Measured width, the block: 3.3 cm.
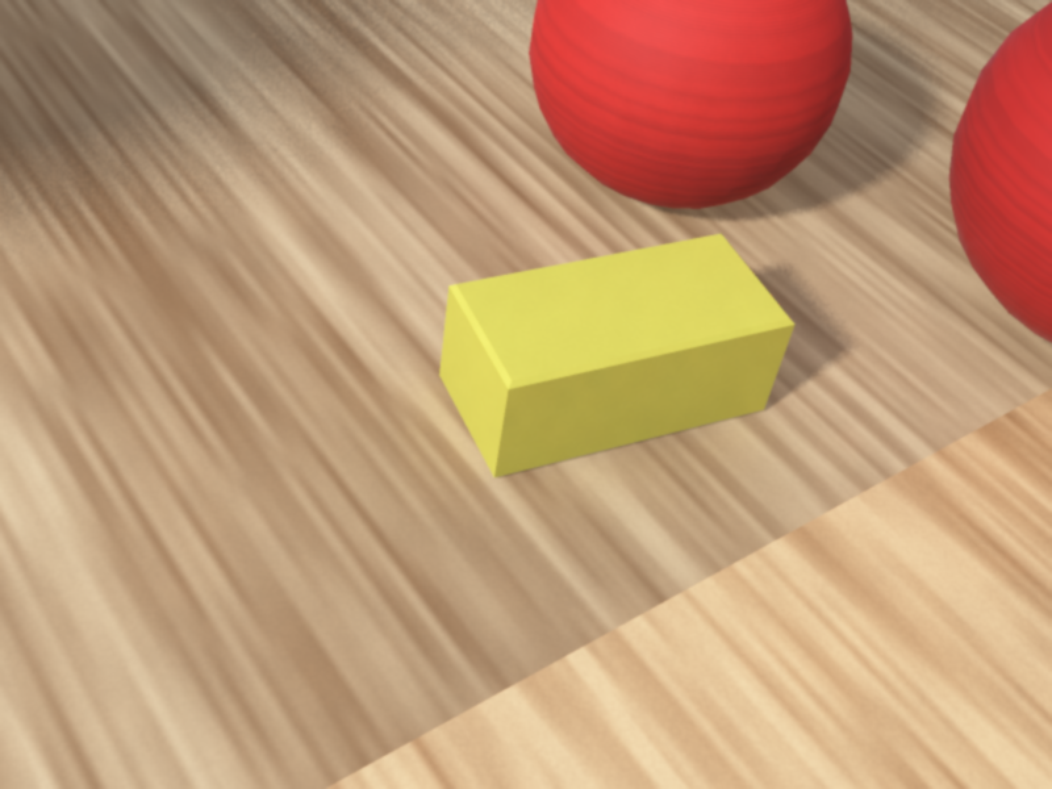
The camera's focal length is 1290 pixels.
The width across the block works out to 3.3 cm.
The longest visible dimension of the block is 5.9 cm.
